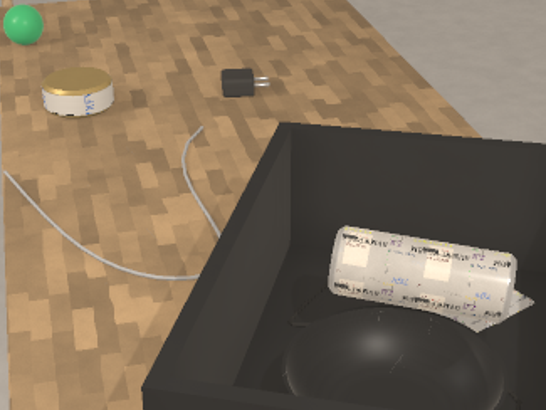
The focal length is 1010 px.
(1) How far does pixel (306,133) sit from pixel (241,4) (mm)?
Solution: ~739 mm
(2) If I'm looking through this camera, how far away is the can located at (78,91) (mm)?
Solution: ~1191 mm
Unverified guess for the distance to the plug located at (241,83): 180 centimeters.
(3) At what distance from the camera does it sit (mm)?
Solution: ~1247 mm
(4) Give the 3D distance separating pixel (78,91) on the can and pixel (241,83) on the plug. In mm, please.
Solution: ~198 mm
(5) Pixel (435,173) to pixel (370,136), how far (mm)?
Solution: ~65 mm
